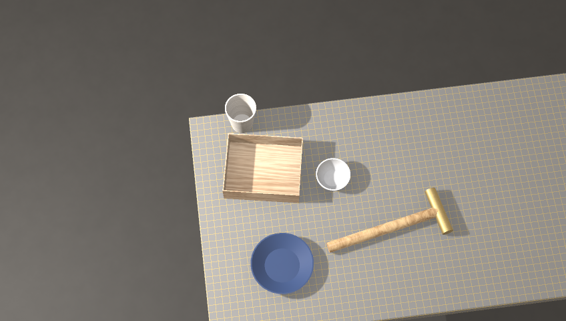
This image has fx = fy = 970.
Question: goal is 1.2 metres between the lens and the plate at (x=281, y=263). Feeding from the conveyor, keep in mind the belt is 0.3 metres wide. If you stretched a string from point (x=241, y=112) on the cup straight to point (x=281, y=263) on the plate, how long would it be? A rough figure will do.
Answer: About 0.4 metres, straight-line.

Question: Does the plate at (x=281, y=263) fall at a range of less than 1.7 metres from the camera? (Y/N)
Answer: N

